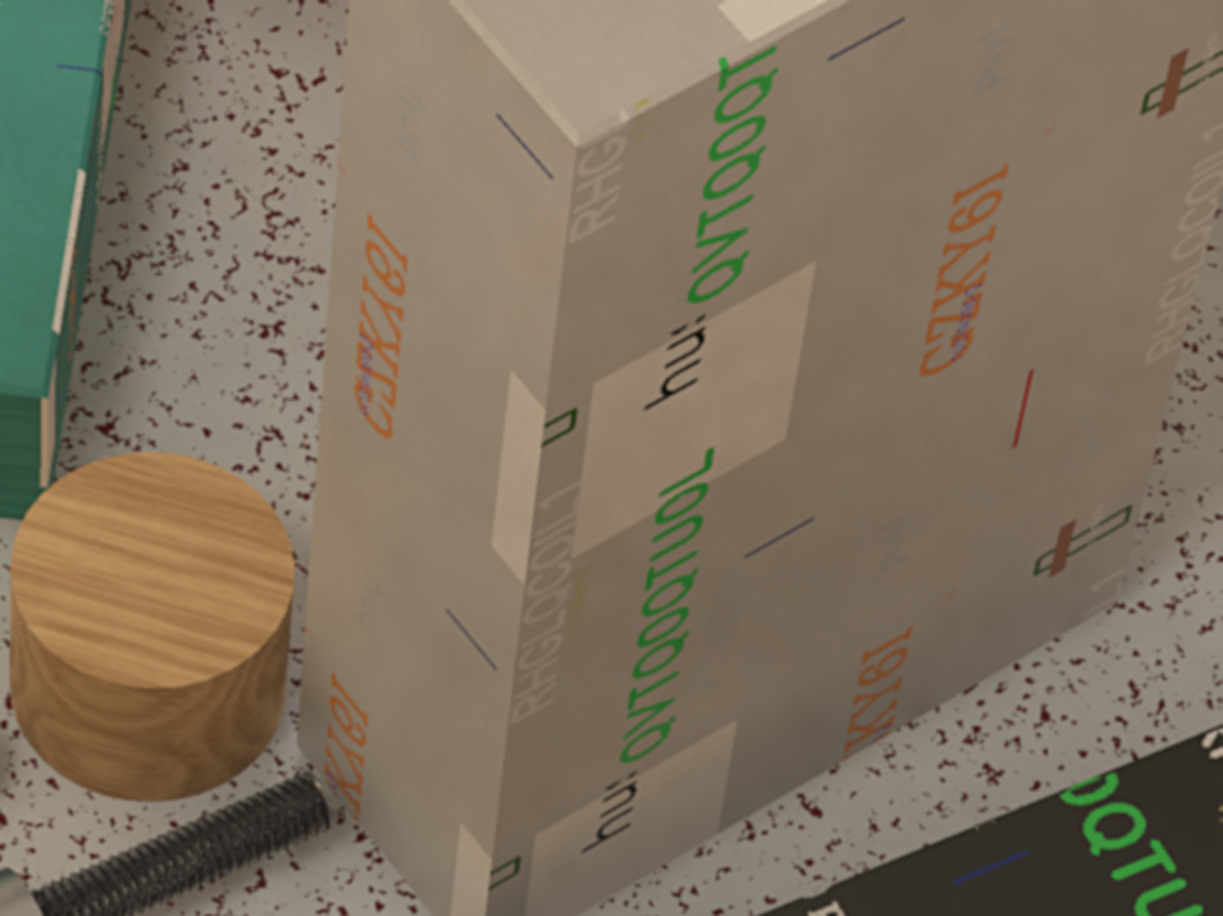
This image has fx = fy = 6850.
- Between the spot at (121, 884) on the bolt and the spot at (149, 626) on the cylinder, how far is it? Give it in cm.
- 3.1 cm
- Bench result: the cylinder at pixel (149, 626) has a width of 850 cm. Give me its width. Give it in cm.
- About 3.3 cm, going by the photo. Is 850 cm a typo?
